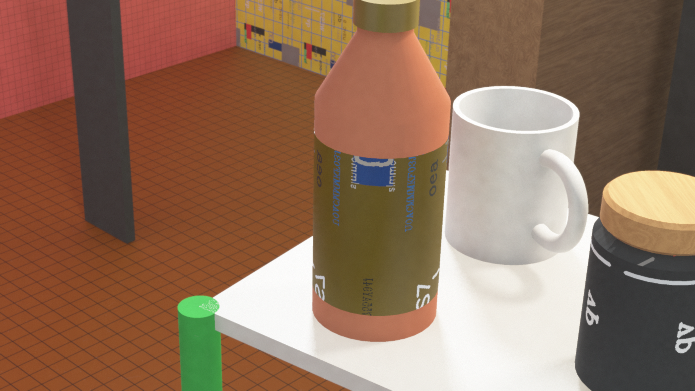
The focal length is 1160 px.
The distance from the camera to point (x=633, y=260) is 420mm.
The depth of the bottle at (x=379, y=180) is 456mm.
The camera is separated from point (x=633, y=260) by 420mm.
